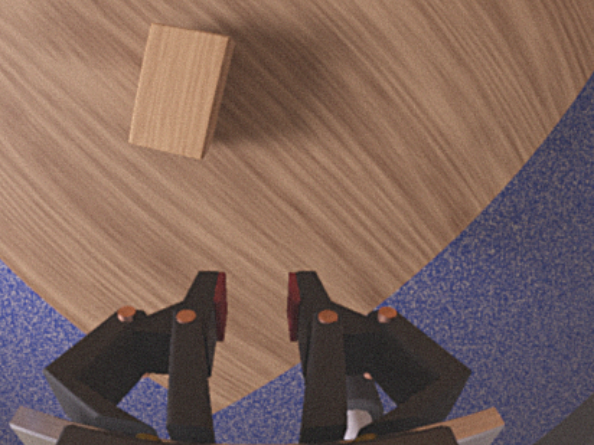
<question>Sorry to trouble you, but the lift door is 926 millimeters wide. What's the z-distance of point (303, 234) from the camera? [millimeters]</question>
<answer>275 millimeters</answer>
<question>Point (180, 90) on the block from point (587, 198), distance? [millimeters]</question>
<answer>1879 millimeters</answer>
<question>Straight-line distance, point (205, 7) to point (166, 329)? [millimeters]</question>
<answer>213 millimeters</answer>
